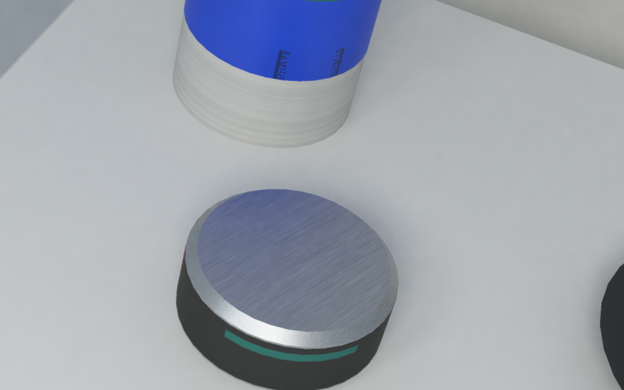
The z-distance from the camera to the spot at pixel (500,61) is 0.72 m.
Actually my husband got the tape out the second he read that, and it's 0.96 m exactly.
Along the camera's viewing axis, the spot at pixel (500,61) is 0.96 m out.
